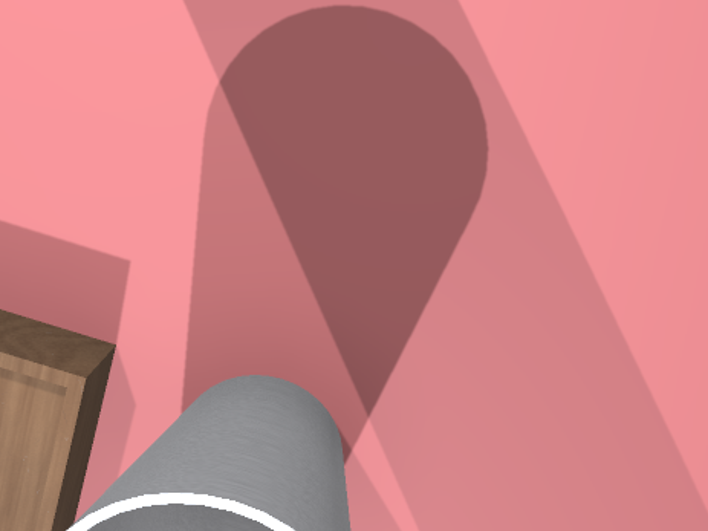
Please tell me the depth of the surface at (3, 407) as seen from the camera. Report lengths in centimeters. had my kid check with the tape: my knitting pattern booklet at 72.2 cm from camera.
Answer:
32.2 cm
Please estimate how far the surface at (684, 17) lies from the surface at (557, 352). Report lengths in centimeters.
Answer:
12 cm
